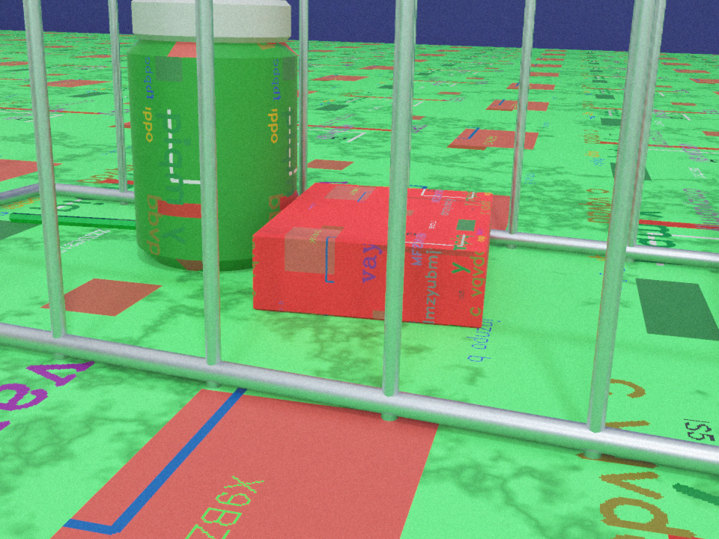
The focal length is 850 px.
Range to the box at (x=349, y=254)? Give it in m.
0.271 metres

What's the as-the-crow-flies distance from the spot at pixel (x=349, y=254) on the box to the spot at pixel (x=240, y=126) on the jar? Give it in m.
0.069 metres

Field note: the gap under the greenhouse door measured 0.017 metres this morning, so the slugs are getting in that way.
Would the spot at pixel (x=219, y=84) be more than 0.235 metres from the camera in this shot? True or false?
true

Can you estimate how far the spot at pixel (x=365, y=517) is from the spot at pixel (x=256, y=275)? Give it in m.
0.125 metres

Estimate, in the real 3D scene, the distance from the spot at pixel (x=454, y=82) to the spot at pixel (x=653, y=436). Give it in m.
1.105 metres

